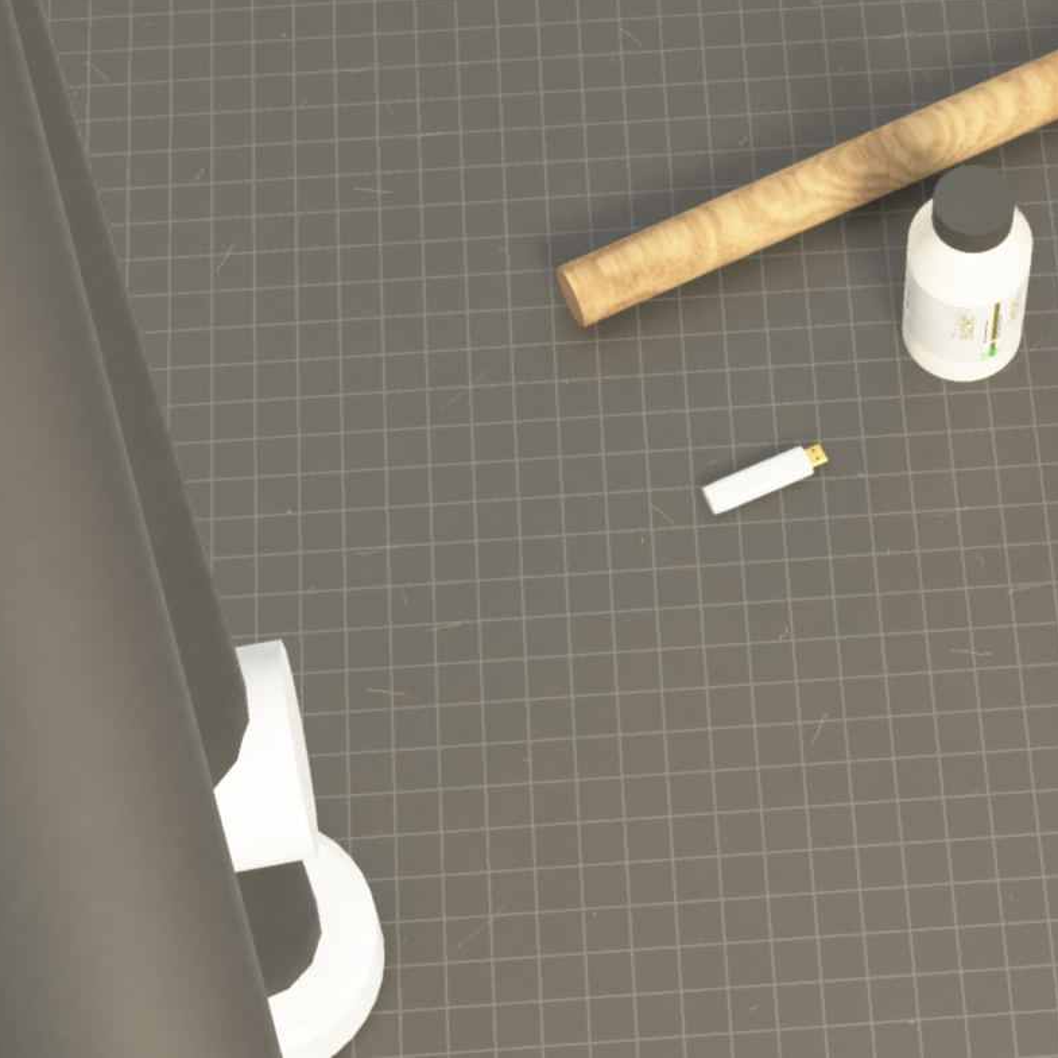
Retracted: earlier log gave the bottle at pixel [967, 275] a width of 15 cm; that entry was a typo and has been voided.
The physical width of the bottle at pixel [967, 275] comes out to 5 cm.
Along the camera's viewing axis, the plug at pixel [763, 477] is 132 cm out.
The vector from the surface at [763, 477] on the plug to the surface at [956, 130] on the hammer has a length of 16 cm.
